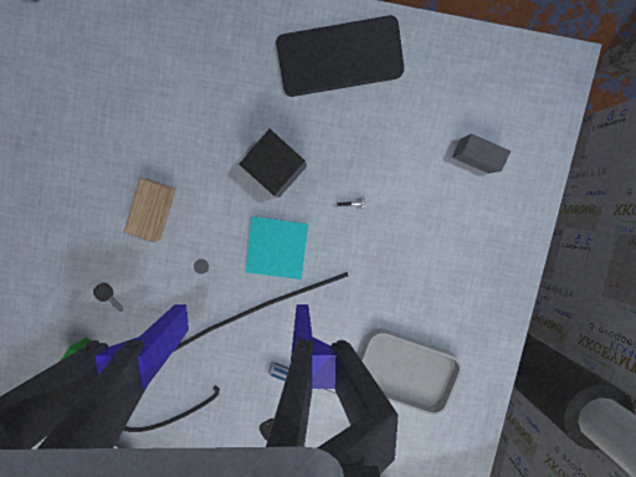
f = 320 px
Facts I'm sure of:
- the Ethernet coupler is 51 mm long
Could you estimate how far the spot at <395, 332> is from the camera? 418 mm.
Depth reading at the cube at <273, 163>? 347 mm.
